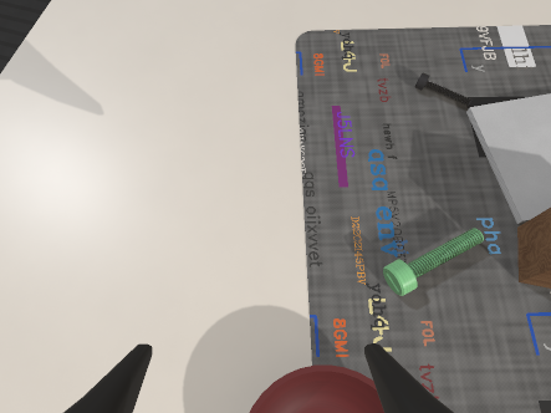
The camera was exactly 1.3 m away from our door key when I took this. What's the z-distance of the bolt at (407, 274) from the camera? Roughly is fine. 0.23 m
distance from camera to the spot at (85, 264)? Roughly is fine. 0.25 m
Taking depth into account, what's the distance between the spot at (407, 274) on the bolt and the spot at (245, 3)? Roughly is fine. 0.25 m
